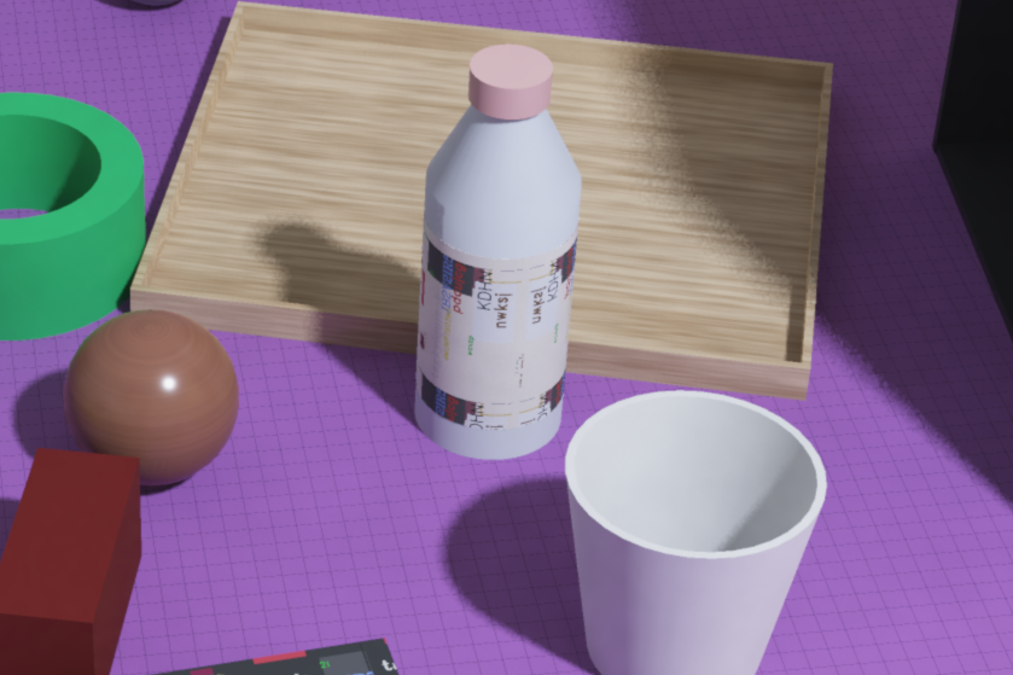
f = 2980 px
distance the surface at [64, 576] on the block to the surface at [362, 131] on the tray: 37 centimetres
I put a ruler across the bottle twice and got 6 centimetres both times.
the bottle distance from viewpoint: 115 centimetres
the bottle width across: 6 centimetres
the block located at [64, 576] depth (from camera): 108 centimetres
